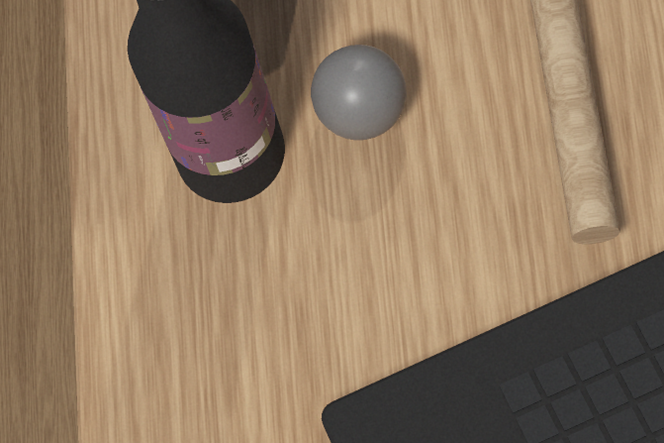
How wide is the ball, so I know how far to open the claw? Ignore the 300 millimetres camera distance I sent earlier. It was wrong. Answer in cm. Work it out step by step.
Depth ≈ 116.2 cm
Edges: (311, 92), (406, 92)
Size in pixels = 406 - 311 = 95 px
Focal length ≈ 2210 px
Actual size = depth * size in pixels / focal length = 116.2 * 95 / 2210 = 5.0 cm
